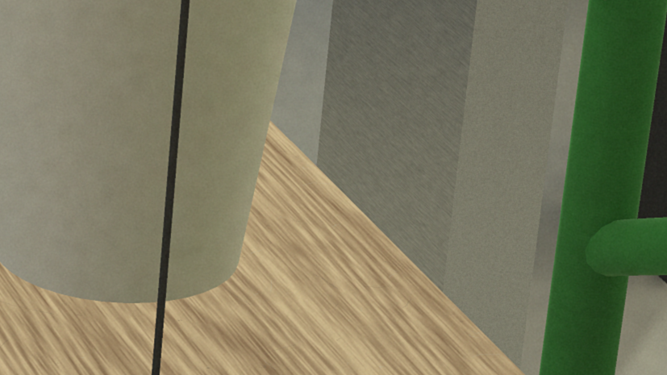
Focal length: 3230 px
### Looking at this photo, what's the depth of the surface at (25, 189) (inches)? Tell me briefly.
Around 30 inches.

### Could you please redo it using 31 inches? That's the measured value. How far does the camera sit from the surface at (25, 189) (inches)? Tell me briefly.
You said it's 31 inches.

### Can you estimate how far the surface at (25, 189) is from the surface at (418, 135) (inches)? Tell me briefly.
It comes to 60.4 inches.

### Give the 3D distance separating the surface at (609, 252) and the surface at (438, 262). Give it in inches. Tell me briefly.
Straight line: 63.1 inches.

